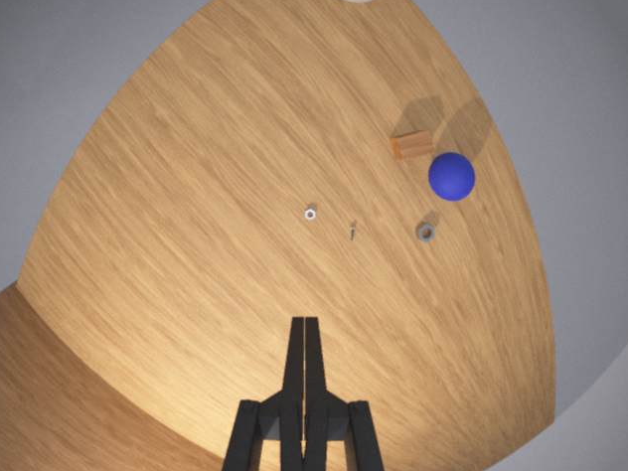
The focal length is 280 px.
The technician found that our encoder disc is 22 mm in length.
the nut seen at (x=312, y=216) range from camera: 379 mm
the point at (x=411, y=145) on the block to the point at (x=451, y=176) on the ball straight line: 63 mm
